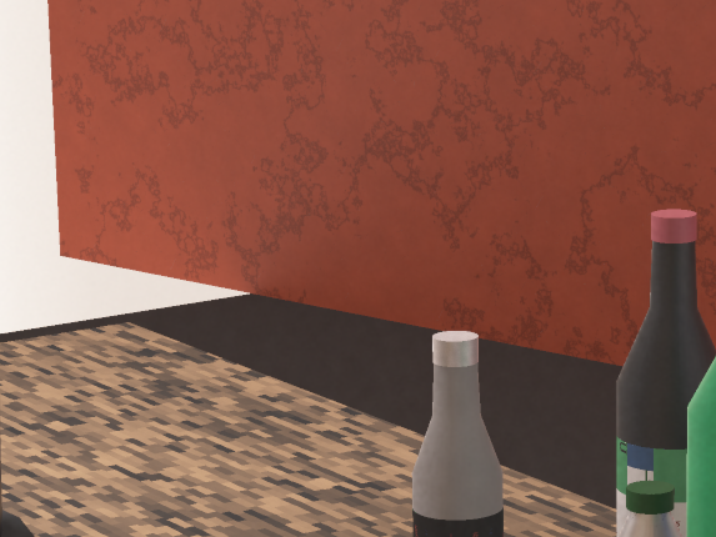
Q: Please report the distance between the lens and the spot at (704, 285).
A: approximately 5.92 m
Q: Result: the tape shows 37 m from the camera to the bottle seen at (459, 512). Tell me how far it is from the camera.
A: About 1.87 m, going by the photo. Is 37 m a typo?
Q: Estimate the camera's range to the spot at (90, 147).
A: approximately 7.18 m
